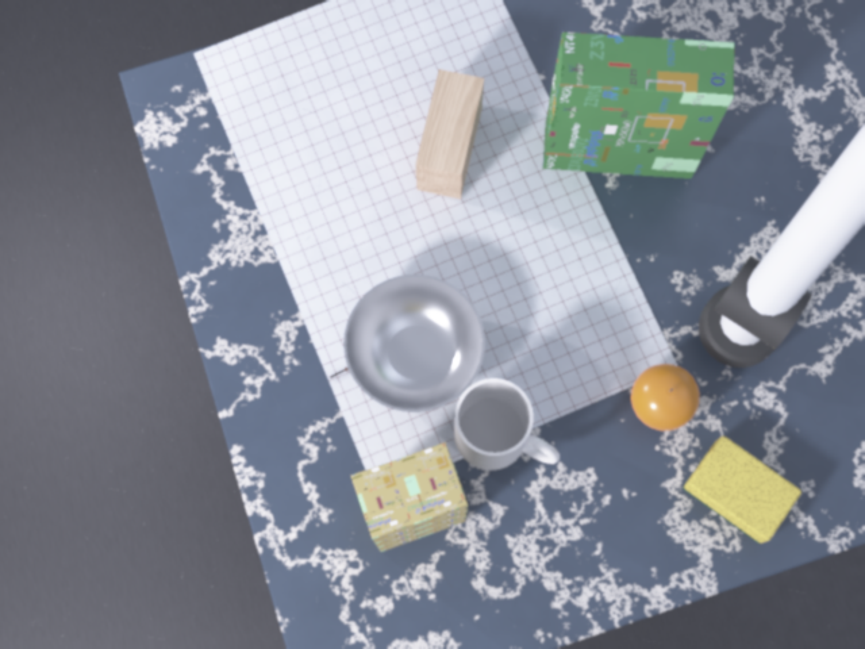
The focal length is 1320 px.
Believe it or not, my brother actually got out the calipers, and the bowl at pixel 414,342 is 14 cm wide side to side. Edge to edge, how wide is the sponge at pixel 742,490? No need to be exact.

About 7 cm

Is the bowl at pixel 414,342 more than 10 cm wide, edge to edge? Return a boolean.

True

